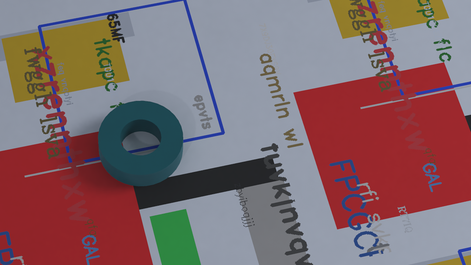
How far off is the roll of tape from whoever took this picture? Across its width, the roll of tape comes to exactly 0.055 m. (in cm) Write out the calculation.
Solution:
Physical size ≈ 5.5 cm (your figure)
Opposite edges: (98, 143), (183, 143)
Size in pixels = 183 - 98 = 85 px
Focal length ≈ 1480 px
Depth = focal length * physical size / size in pixels = 1480 * 5.5 / 85 = 95.8 cm
